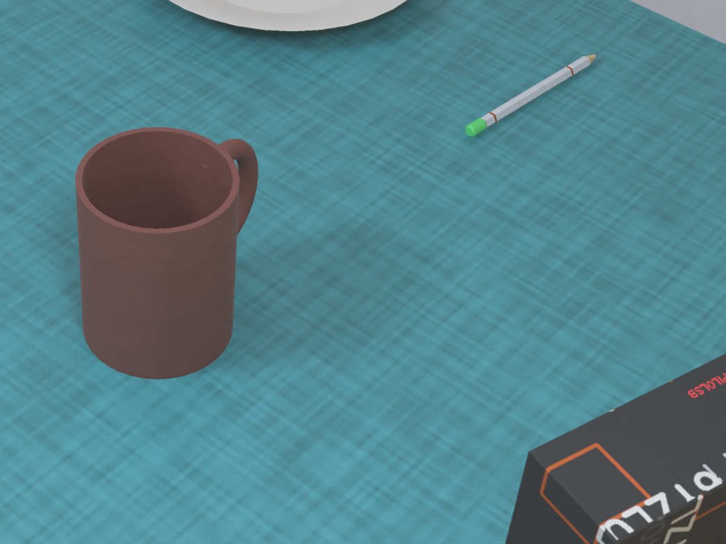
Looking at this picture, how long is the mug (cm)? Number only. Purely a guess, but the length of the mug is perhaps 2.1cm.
11.7
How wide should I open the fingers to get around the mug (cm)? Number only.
7.2
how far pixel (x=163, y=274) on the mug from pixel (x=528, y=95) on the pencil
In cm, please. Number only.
30.5
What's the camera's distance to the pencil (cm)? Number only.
89.3
